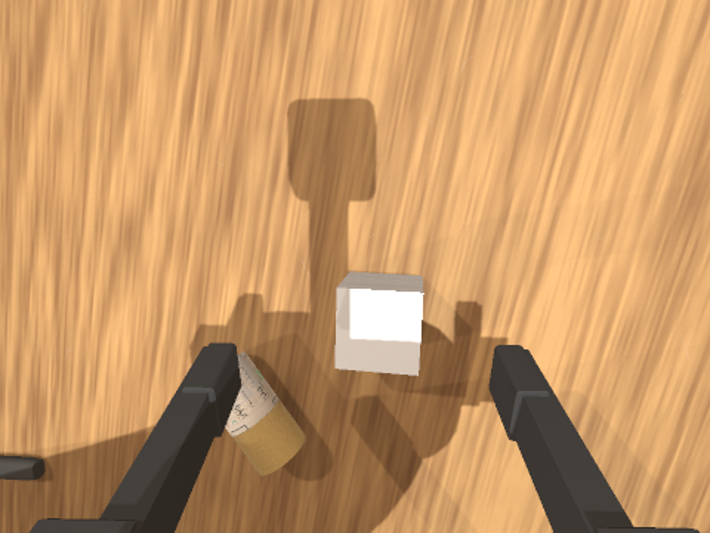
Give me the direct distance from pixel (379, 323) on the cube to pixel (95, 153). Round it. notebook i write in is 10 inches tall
6 inches
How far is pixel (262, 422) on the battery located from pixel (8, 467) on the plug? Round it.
6 inches
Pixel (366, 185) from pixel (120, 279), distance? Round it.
5 inches
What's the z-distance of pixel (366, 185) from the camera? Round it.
7 inches
